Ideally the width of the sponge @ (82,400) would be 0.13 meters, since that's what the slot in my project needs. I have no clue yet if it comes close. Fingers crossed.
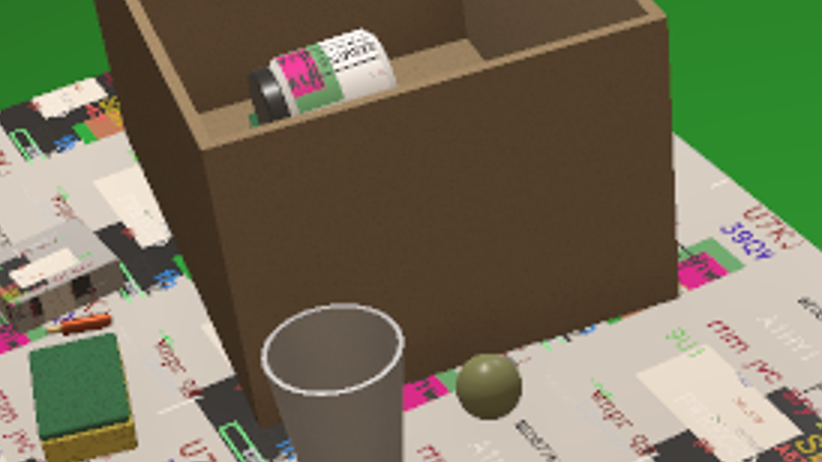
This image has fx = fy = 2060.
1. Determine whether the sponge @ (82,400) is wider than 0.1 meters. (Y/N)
N
